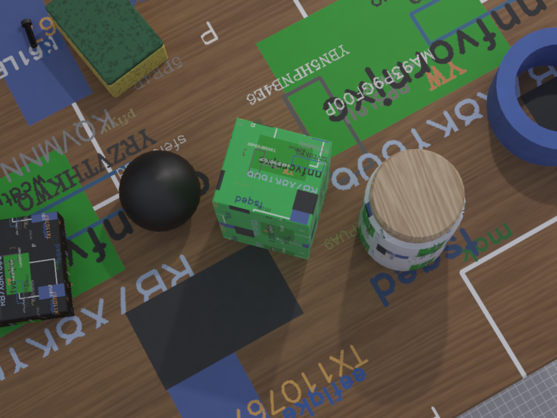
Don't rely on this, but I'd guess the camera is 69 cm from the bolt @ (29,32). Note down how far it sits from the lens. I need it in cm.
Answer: 93.8 cm
